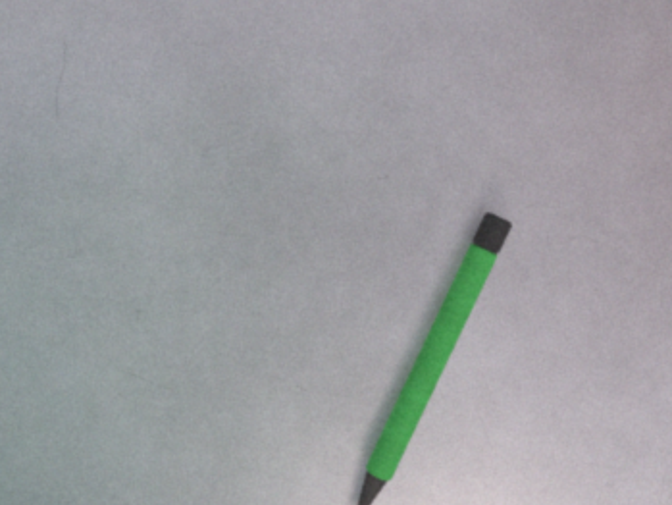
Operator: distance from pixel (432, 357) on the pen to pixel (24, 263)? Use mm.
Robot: It comes to 140 millimeters.
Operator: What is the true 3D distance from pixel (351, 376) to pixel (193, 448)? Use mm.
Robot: That's roughly 60 millimeters.
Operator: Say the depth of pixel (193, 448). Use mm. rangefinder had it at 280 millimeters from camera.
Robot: 280 millimeters from the camera.
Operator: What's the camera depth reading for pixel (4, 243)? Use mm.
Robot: It's 274 millimeters away.
